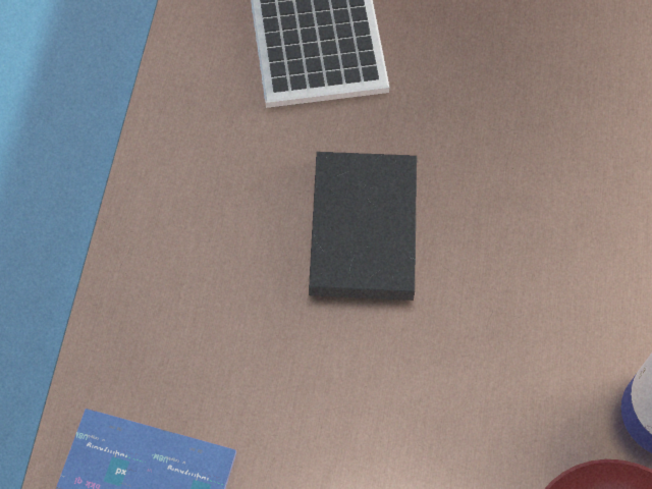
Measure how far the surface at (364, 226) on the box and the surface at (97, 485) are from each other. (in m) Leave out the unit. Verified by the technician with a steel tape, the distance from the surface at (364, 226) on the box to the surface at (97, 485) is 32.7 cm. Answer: 0.327
